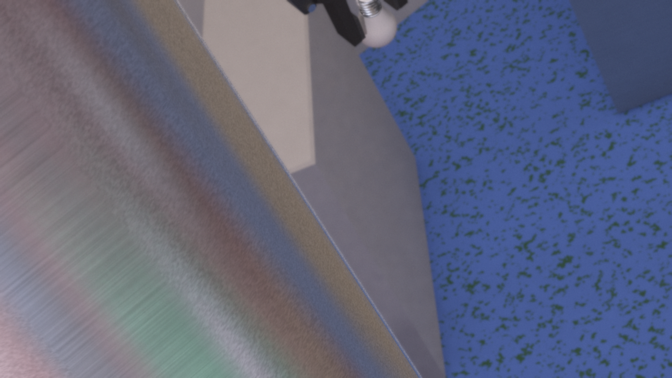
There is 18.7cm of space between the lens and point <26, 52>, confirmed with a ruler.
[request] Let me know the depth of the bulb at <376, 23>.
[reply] 76.4cm.
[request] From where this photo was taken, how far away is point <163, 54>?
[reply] 20.9cm.
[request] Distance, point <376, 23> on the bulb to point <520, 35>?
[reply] 182.1cm.
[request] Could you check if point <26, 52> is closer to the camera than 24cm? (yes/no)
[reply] Yes.
